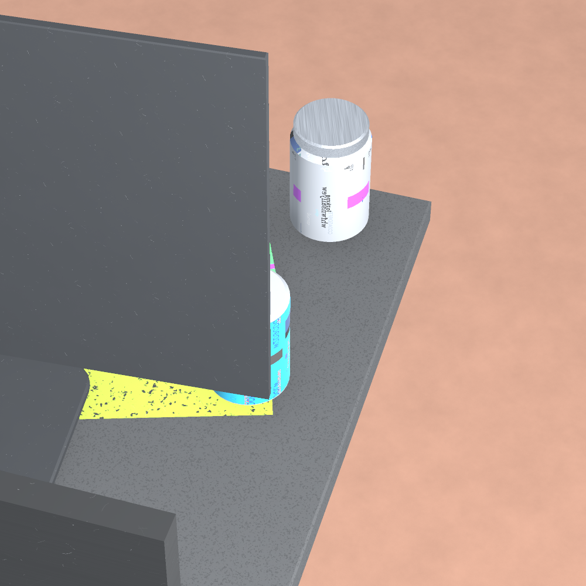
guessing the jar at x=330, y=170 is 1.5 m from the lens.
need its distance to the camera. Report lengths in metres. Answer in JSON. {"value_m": 1.78}
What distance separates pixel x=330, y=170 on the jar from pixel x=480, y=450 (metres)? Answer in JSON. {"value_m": 0.85}
